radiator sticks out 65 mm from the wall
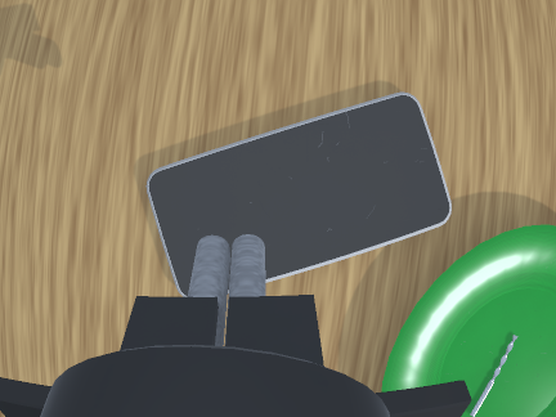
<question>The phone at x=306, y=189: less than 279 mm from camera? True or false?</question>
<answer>True.</answer>
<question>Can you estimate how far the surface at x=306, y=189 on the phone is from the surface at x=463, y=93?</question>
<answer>Approx. 103 mm.</answer>
